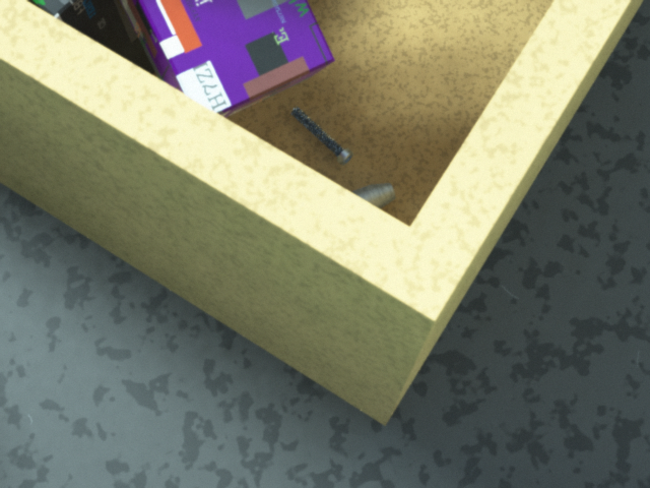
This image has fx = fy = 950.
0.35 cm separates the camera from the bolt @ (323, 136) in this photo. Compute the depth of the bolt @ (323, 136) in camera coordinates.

That 0.35 cm doesn't fit this picture. I'd estimate 0.35 m.

